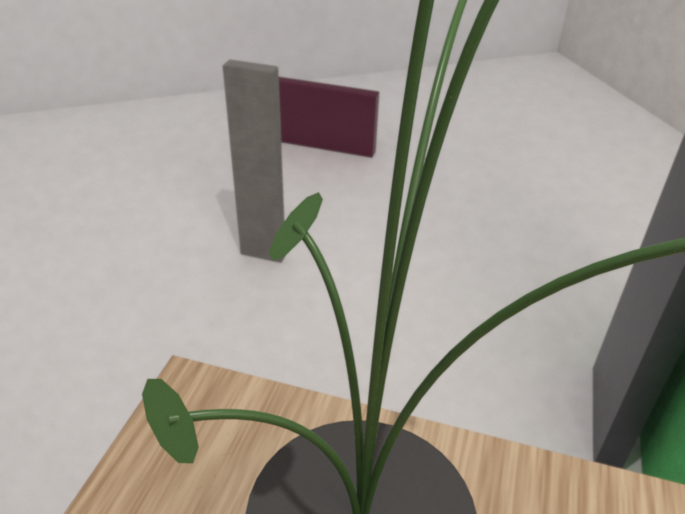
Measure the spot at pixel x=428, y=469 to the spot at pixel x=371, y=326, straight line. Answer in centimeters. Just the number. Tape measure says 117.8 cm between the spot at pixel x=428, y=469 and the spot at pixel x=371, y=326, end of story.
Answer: 117.8
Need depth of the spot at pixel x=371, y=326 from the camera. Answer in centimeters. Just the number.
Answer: 147.9
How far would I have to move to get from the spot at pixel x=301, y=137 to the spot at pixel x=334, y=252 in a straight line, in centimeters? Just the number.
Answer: 56.8
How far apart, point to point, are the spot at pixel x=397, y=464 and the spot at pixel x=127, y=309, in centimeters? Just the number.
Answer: 131.1
